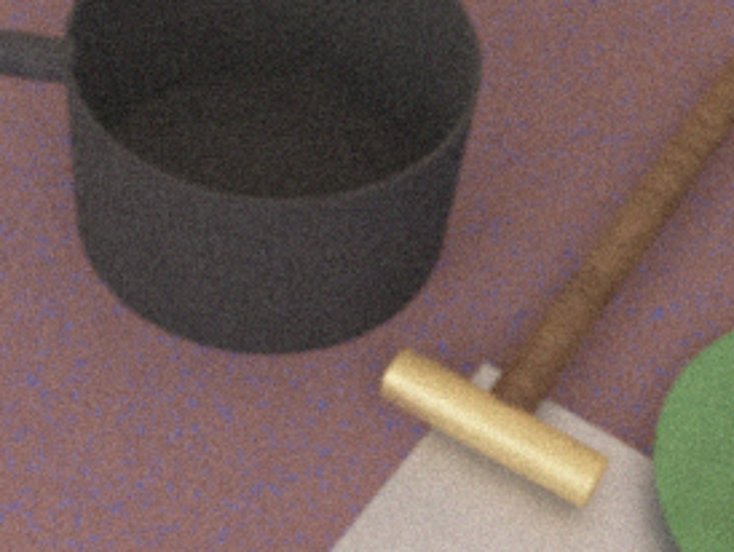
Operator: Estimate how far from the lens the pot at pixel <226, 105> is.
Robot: roughly 100 cm
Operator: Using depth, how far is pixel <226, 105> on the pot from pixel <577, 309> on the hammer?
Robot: roughly 23.2 cm
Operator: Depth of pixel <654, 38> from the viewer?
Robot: roughly 107.3 cm
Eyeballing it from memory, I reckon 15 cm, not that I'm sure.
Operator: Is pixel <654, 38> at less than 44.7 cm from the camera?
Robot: no
